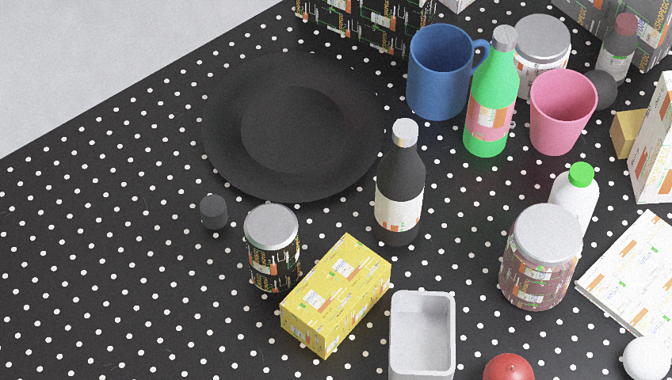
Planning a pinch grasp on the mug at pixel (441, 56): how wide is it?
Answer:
The mug at pixel (441, 56) measures 0.3 ft across.
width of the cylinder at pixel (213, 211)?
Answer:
The span of the cylinder at pixel (213, 211) from edge to edge is 0.1 ft.
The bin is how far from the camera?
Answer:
The depth of the bin is 4.9 ft.
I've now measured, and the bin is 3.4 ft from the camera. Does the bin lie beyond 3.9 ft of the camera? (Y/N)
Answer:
N
